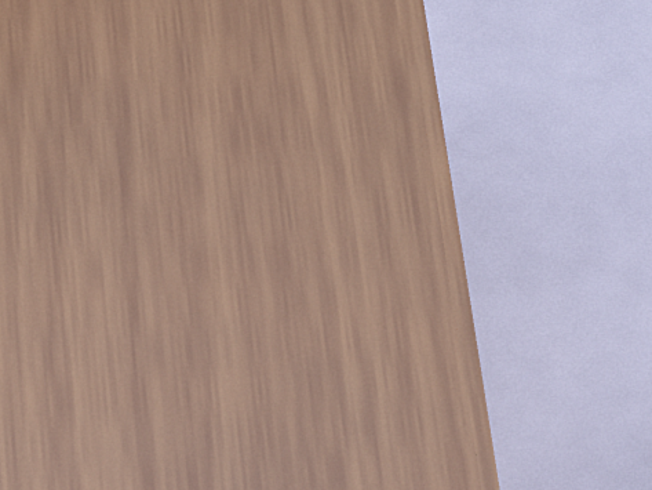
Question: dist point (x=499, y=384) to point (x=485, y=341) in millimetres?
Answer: The distance from point (x=499, y=384) to point (x=485, y=341) is 17 mm.

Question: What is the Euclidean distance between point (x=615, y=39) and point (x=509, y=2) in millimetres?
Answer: The direct distance between point (x=615, y=39) and point (x=509, y=2) works out to 35 mm.

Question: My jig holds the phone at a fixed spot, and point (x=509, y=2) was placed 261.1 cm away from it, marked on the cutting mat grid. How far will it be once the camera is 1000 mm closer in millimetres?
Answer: Going by the figure you gave, it's 1611 mm.

